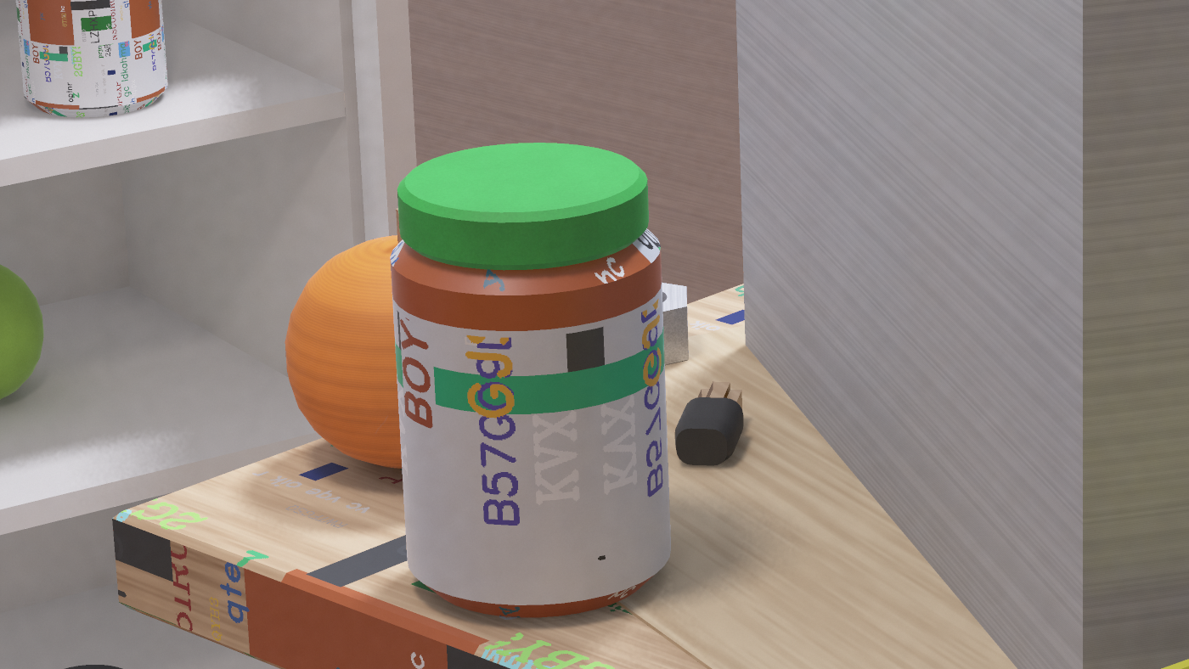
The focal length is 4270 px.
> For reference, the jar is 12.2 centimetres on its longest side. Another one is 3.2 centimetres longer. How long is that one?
15.4 centimetres.
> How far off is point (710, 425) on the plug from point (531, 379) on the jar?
Approx. 13 centimetres.
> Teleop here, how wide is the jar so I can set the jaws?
Approx. 6.8 centimetres.
